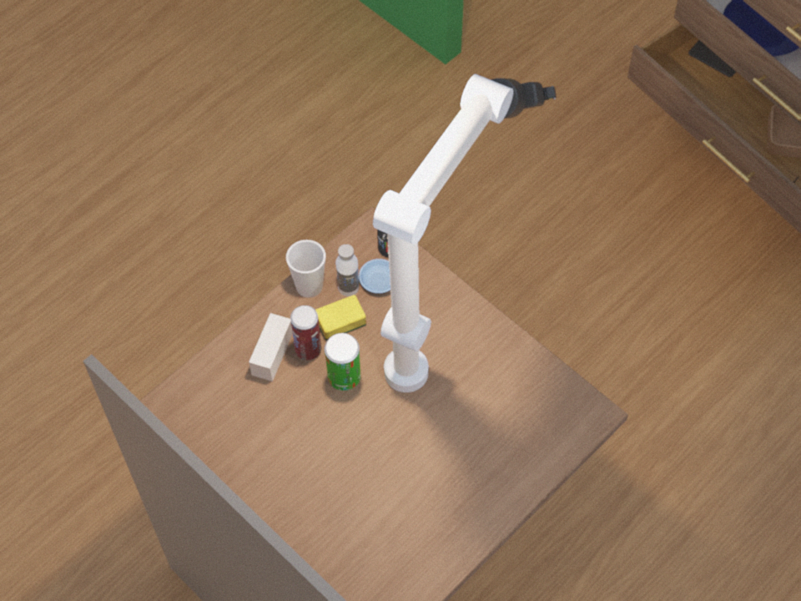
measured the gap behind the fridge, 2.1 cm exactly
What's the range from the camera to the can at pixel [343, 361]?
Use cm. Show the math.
True size ≈ 6.4 cm
Endpoints: (326, 363), (359, 360)
Size in the image = √((359 - 326)² + (363 - 360)²) = 33 px
Focal length ≈ 1400 px
Distance = focal length × true size / size in the image = 1400 × 6.4 / 33 = 271.5 cm
